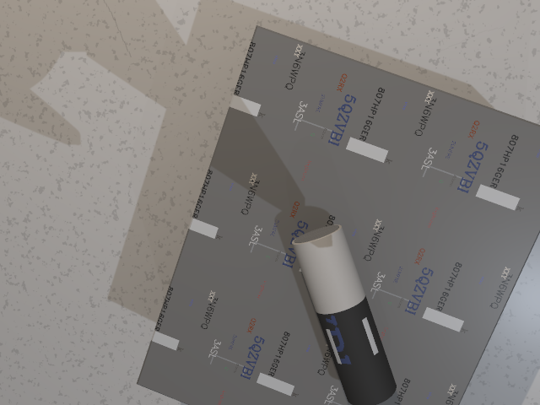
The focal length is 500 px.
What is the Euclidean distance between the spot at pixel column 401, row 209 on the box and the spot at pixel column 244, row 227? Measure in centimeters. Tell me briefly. Looks like 6.5 centimeters.
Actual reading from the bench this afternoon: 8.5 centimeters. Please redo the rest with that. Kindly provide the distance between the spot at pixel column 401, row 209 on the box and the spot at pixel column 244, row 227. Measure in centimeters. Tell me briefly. I get 8.5 centimeters.
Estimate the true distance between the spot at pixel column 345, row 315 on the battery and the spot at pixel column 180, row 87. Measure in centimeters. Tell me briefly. It comes to 19.6 centimeters.
